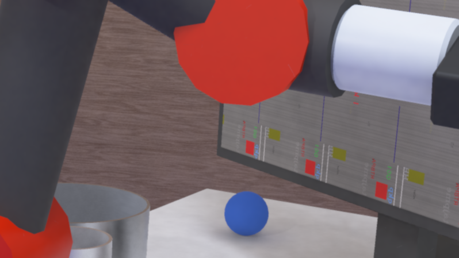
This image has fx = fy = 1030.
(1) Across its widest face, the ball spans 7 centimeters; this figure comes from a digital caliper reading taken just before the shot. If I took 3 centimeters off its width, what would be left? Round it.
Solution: 4 centimeters
